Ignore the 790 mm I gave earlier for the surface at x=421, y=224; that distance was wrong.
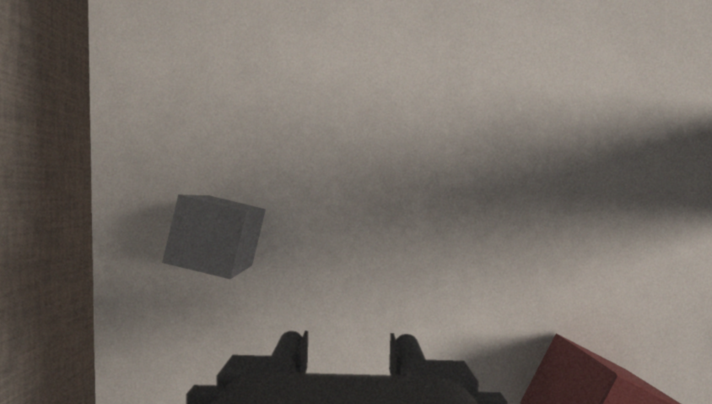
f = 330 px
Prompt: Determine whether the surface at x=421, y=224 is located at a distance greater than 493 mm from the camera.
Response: no

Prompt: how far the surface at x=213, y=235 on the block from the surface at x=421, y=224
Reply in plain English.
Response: About 140 mm apart.

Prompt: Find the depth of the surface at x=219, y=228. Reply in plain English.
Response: Close to 200 mm.

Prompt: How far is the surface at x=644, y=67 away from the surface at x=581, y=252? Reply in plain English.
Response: Just about 142 mm.

